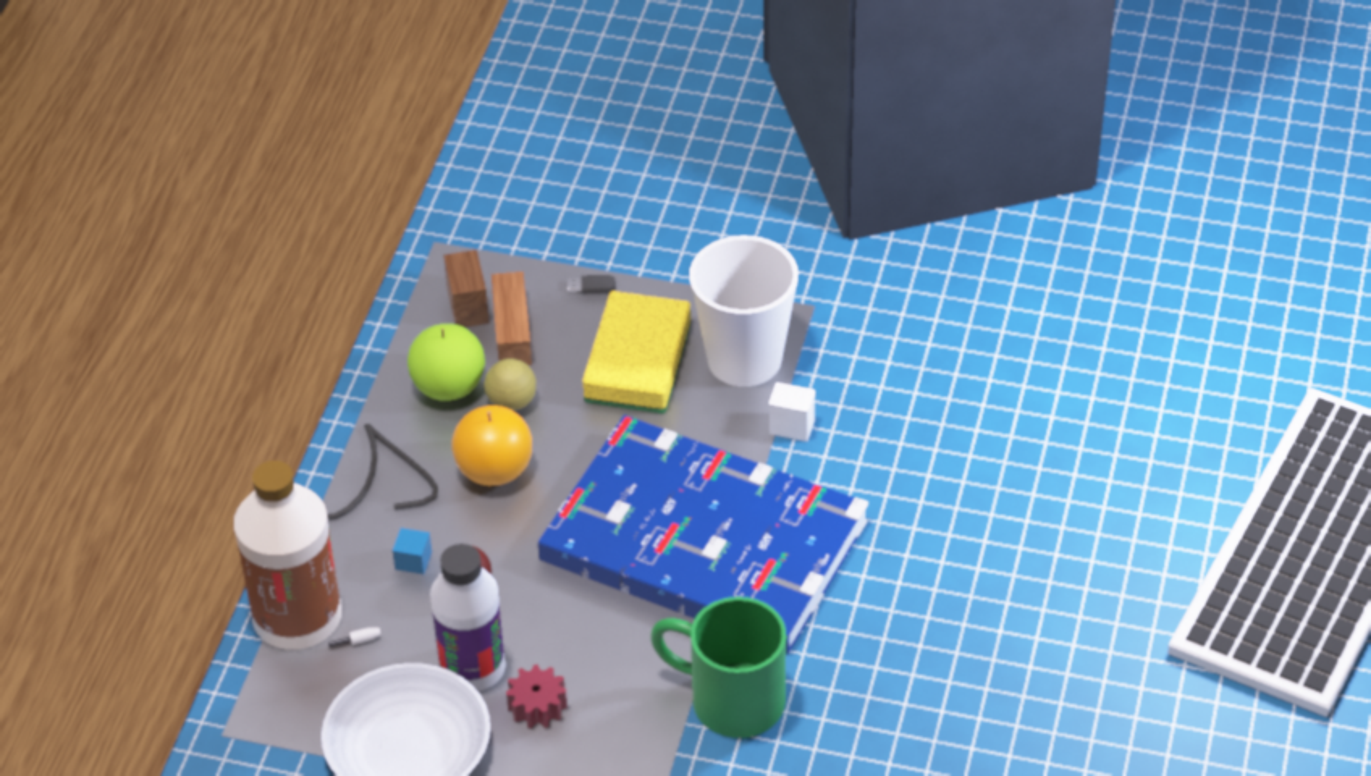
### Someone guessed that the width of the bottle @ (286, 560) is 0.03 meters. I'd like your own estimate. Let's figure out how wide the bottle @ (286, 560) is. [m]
0.07

